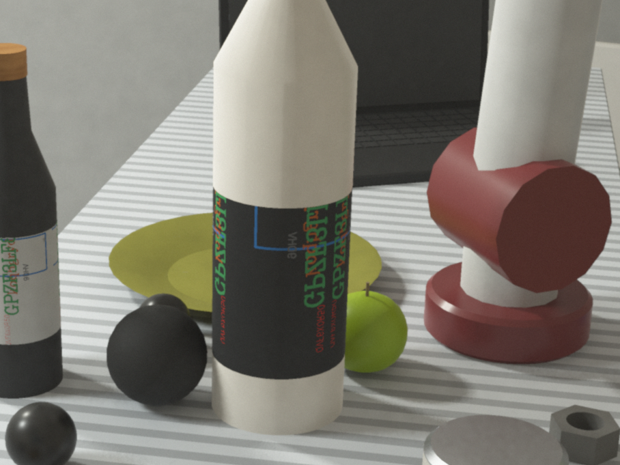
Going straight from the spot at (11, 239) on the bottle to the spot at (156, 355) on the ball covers 11.9 centimeters.
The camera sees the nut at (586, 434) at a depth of 85.2 centimeters.
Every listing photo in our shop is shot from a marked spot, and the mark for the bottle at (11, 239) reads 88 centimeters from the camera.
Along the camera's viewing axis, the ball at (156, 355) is 88 centimeters out.
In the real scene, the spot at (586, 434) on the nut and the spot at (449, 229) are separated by 22 centimeters, point to point.
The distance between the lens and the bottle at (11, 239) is 88 centimeters.
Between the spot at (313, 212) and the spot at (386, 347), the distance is 15.3 centimeters.
